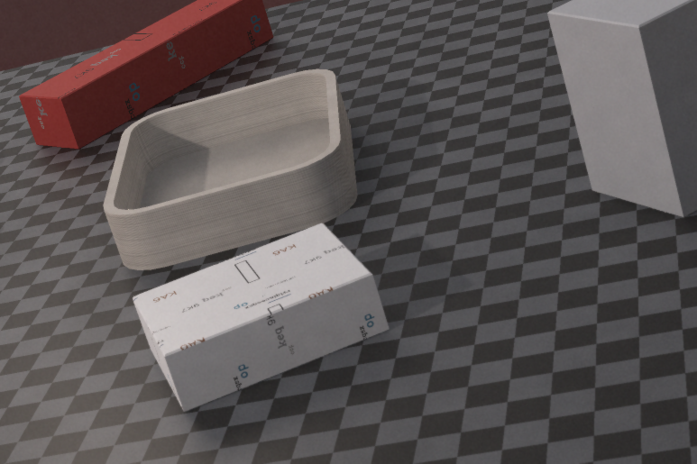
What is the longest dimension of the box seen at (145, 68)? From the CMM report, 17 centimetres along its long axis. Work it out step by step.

Physical span = 17.0 cm (your figure)
So the length is 17.0 cm.
